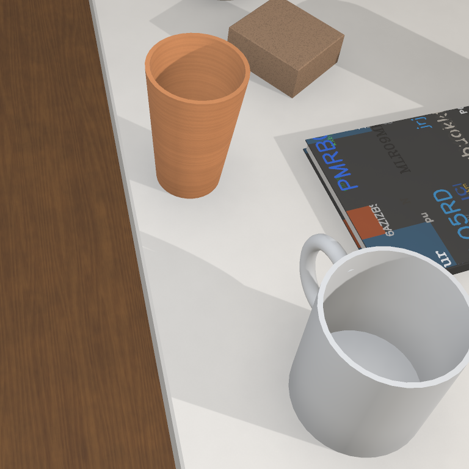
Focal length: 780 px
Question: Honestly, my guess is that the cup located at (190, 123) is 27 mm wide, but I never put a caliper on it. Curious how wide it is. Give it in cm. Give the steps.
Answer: Distance ≈ 49.9 cm
Edge pixels: (150, 120), (239, 110)
Span in the image = √((239 − 150)² + (120 − 110)²) = 90 px
Physical span = distance × span in the image / focal length = 49.9 × 90 / 780 = 5.8 cm
